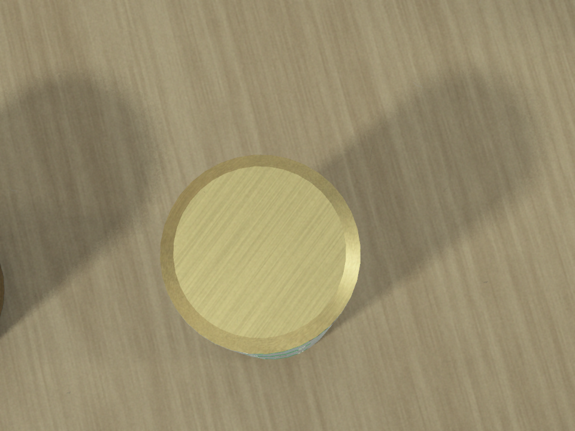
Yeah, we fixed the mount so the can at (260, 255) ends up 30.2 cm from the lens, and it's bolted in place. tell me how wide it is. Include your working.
Depth = 30.2 cm (from the question)
Opposite edges: (166, 219), (353, 289)
Size in the image = √((353 - 166)² + (289 - 219)²) = 200 px
Focal length ≈ 1010 px
Real size = depth × size in the image / focal length = 30.2 × 200 / 1010 = 6.0 cm
